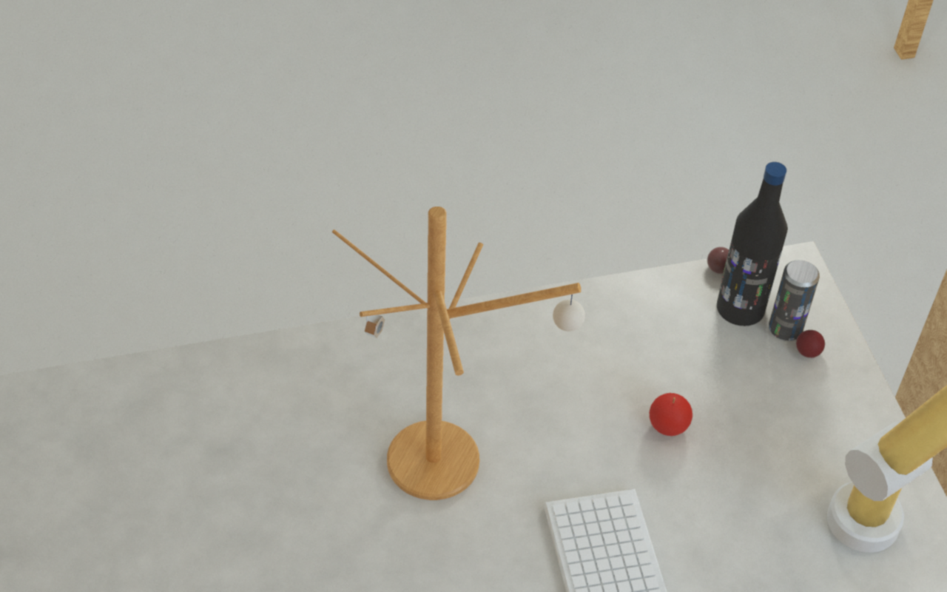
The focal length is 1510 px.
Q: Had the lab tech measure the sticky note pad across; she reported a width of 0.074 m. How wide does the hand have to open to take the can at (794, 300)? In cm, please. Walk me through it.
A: Distance ≈ 224.3 cm
Endpoints: (776, 295), (811, 305)
Size in pixels = √((811 − 776)² + (305 − 295)²) = 36 px
Real size = distance × size in pixels ÷ focal length = 224.3 × 36 ÷ 1510 = 5.3 cm
